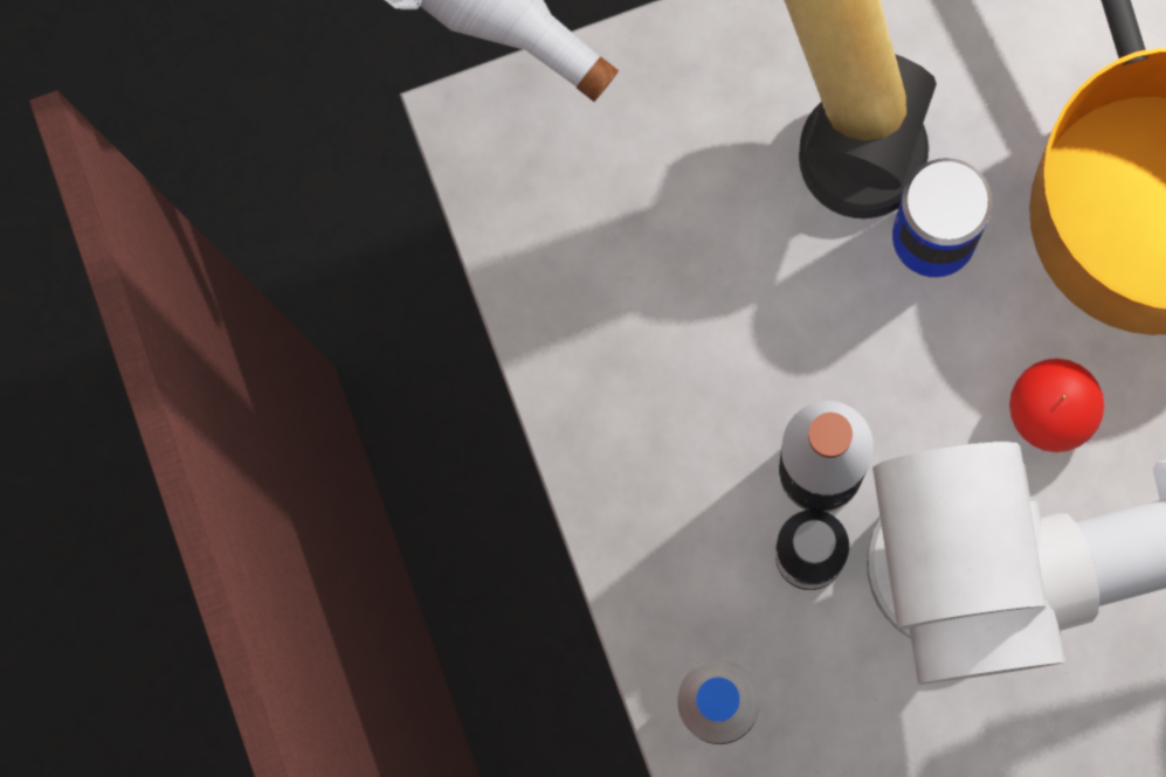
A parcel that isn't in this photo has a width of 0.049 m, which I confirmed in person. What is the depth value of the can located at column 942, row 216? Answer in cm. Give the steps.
Actual size ≈ 6.4 cm
Edge pixels: (900, 204), (983, 231)
Apparent size = √((983 - 900)² + (231 - 204)²) = 87 px
Focal length ≈ 2330 px
Depth = focal length × actual size / apparent size = 2330 × 6.4 / 87 = 171.4 cm
